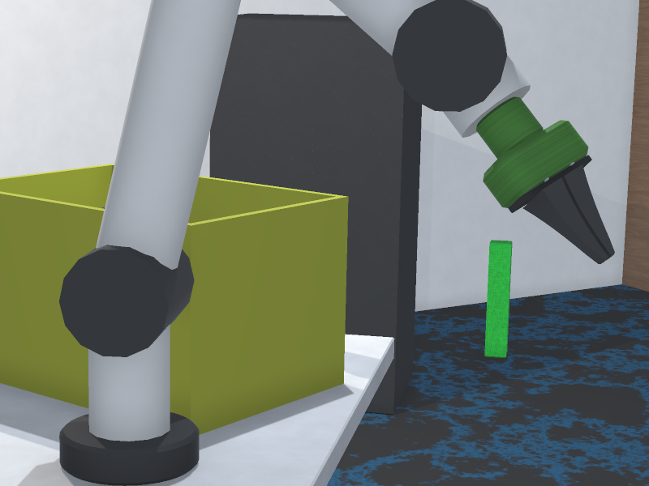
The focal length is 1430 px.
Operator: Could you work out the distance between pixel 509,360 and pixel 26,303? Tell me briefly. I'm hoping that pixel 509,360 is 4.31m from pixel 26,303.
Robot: Roughly 2.91m in a straight line.
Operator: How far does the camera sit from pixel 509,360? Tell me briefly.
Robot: About 4.34m.
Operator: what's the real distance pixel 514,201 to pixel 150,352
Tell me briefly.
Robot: 0.36m or so.
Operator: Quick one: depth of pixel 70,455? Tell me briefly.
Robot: Depth: 1.33m.
